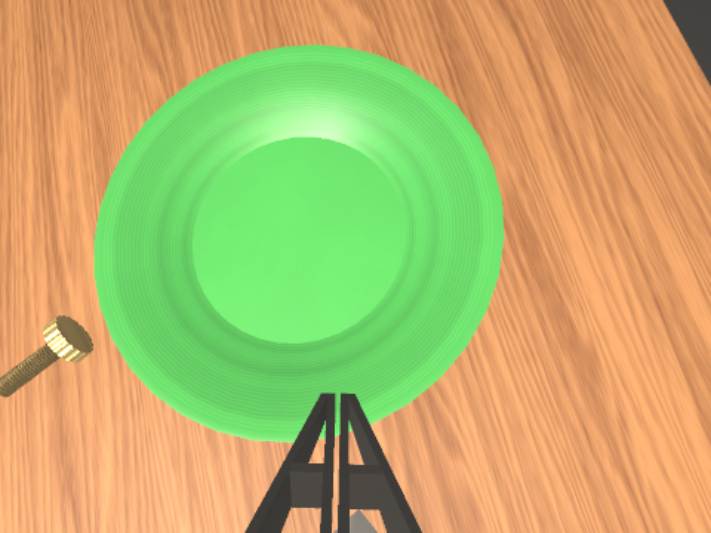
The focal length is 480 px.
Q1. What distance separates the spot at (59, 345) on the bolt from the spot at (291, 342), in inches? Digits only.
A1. 3.4

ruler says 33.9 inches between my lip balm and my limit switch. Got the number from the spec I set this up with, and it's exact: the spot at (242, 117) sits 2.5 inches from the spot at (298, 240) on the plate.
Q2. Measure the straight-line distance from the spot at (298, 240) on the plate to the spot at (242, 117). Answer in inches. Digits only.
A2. 2.5

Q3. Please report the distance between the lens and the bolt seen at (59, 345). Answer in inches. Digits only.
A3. 7.4

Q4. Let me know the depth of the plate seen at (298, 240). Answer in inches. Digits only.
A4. 8.1

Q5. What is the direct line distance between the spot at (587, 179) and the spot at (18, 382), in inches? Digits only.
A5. 9.9

